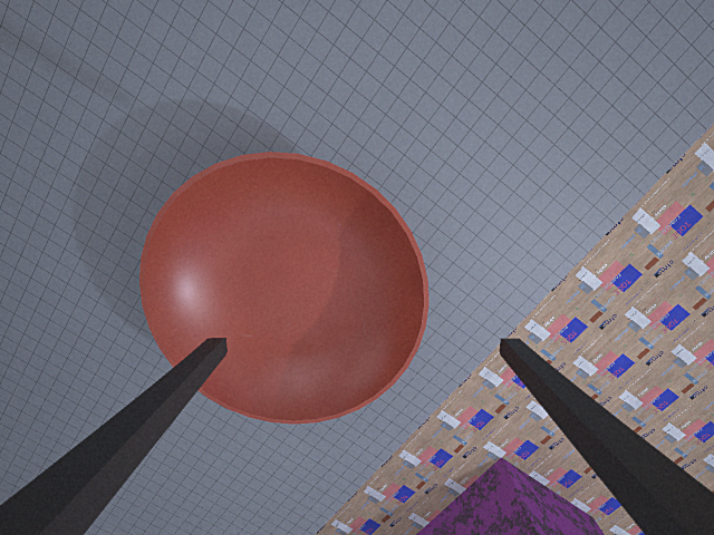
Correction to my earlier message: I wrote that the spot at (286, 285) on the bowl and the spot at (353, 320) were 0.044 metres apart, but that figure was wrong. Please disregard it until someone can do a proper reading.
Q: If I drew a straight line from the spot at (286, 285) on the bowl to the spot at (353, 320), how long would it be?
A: 0.055 metres
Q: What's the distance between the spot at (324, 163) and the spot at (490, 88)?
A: 0.115 metres
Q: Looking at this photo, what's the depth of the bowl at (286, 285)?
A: Approximately 0.236 metres.
